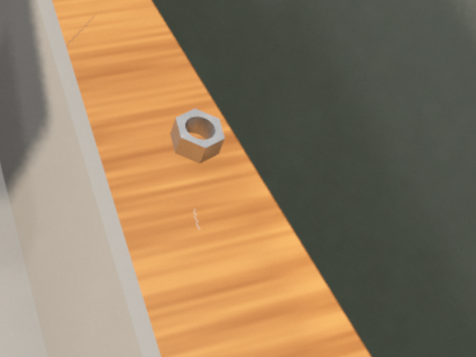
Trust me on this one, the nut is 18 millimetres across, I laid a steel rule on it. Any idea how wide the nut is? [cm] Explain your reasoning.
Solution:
Physical size ≈ 1.8 cm, as given
So the width is 1.8 cm.
